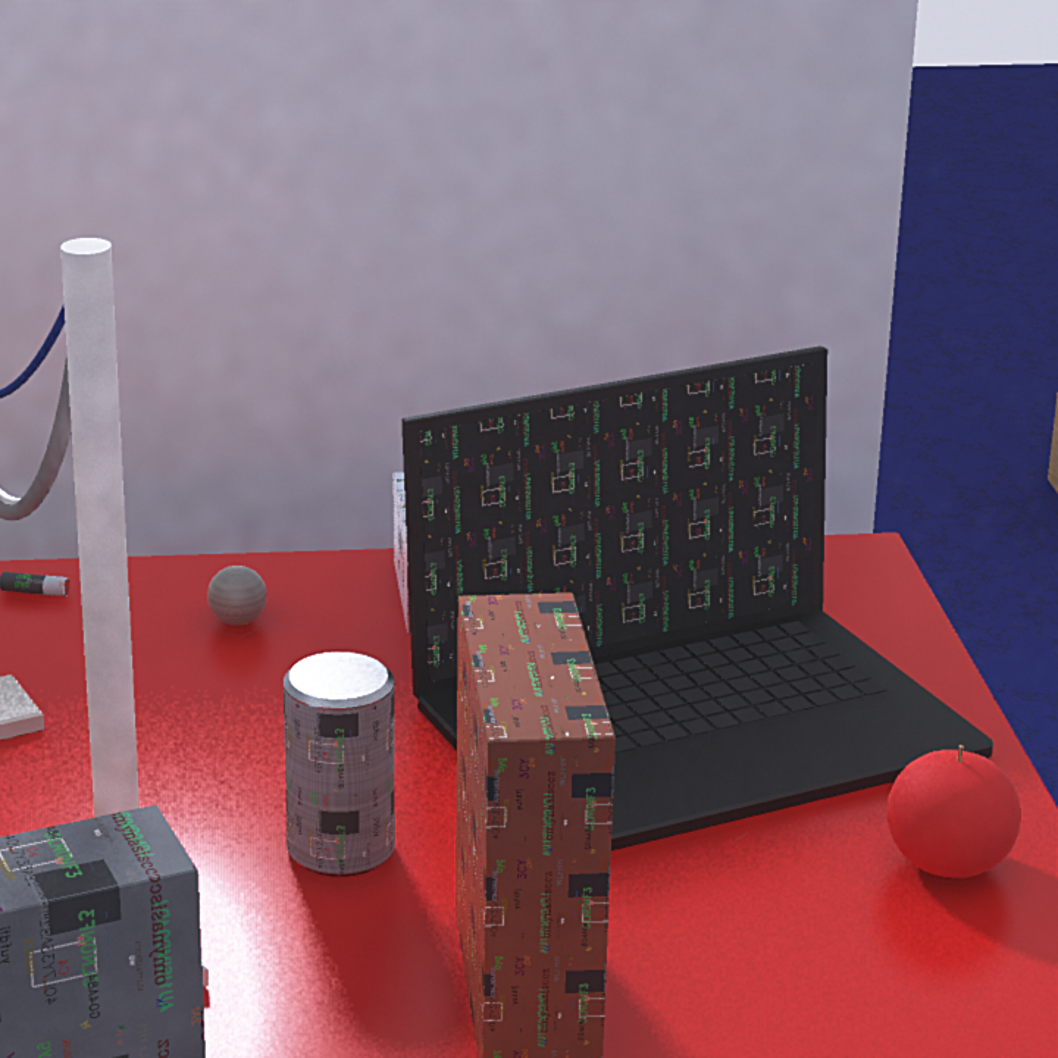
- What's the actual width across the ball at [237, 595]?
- 4cm
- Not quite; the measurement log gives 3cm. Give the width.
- 3cm
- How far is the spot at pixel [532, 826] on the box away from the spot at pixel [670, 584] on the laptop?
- 37cm
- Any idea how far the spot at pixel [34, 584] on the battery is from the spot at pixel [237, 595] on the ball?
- 12cm
